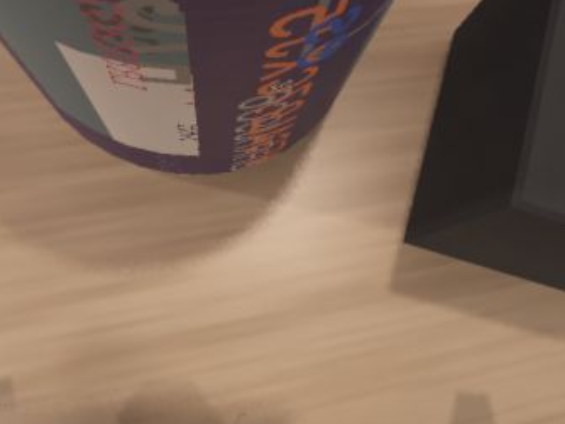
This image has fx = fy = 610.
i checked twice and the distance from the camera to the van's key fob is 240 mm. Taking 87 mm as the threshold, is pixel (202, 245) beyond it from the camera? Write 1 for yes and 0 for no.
1
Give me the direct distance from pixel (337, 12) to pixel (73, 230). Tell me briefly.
Just about 88 mm.
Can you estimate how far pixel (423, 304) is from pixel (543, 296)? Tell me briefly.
Looks like 31 mm.
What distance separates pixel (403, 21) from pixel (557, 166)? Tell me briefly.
Straight line: 77 mm.
